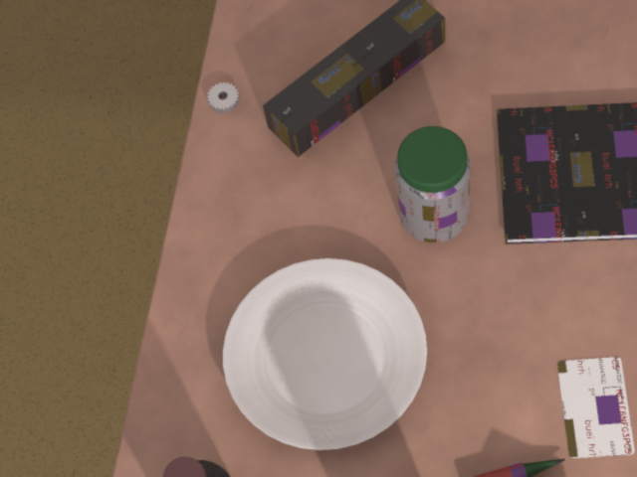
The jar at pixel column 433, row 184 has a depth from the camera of 114.8 cm.
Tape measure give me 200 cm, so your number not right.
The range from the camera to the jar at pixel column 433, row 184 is 200 cm.
